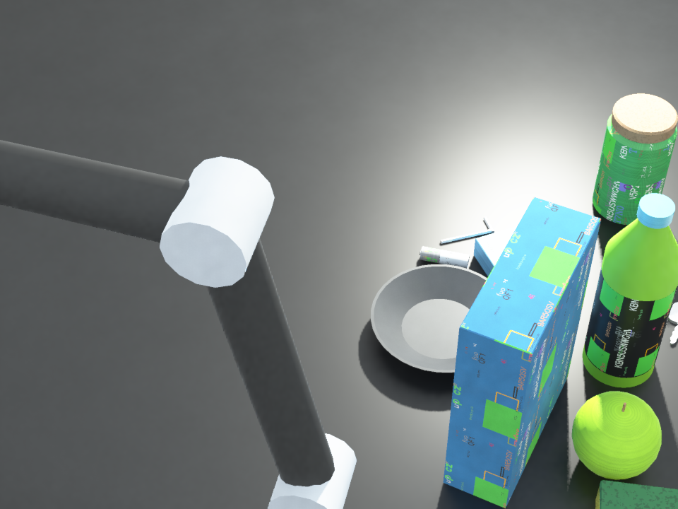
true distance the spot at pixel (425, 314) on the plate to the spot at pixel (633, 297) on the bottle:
230 mm.
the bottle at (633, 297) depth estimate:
1086 mm.
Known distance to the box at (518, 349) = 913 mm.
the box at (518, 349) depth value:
913 mm.
